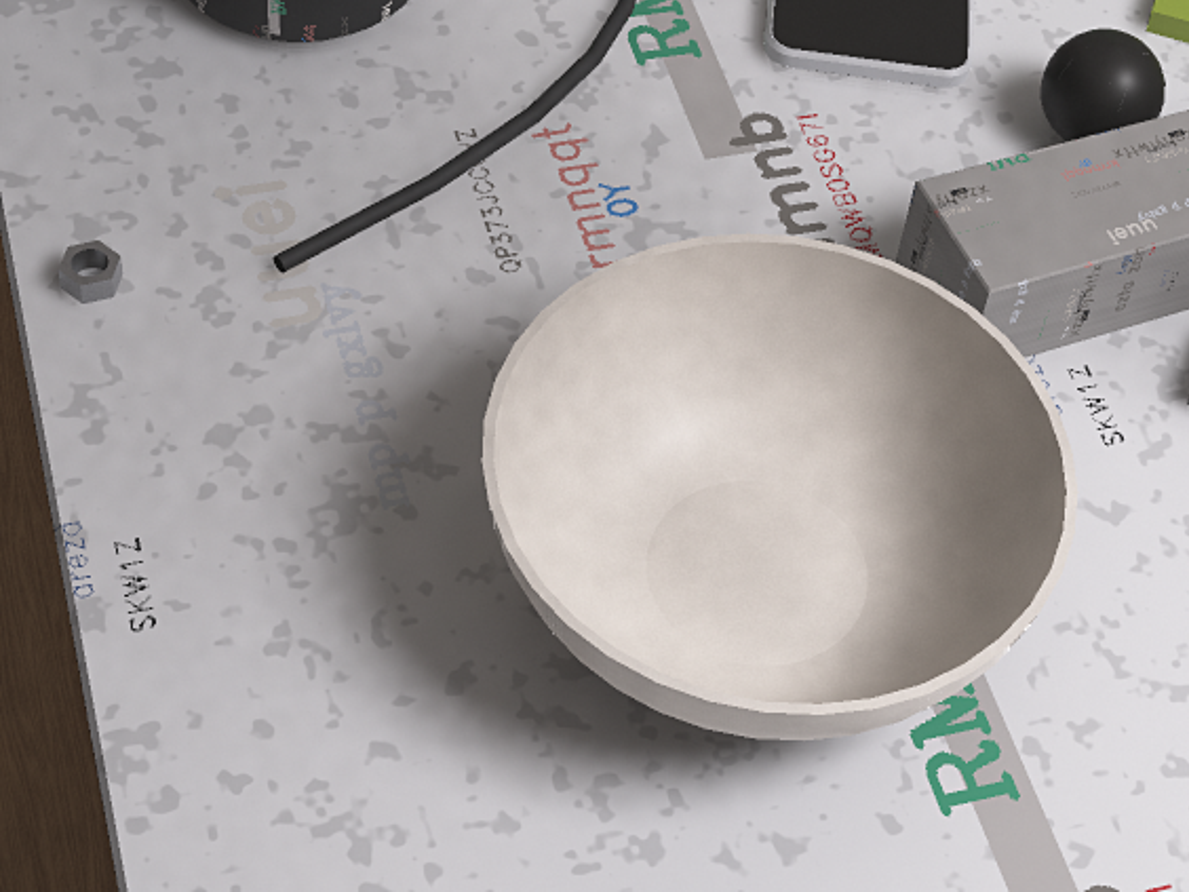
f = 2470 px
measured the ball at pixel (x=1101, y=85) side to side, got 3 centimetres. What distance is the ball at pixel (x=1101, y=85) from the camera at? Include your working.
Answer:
Actual span = 3.0 cm, as given
Opposite edges: (1041, 95), (1158, 65)
Span in pixels = √((1158 − 1041)² + (95 − 65)²) = 121 px
Distance from the camera = focal length × actual span ÷ span in pixels = 2470 × 3.0 ÷ 121 = 61.2 cm
